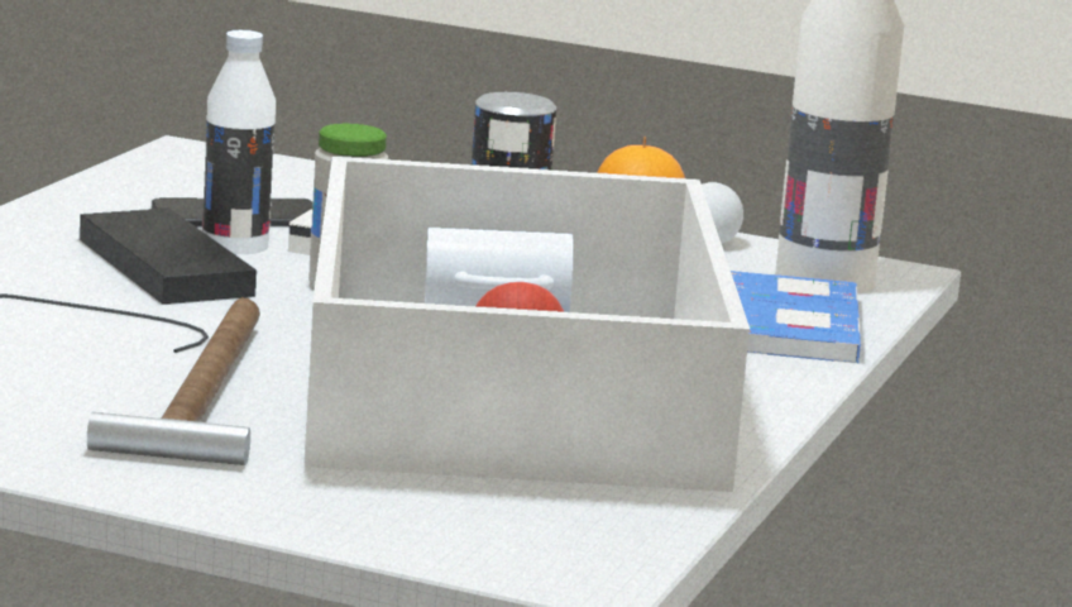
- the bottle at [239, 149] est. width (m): 0.06
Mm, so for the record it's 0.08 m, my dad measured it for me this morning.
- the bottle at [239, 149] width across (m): 0.08
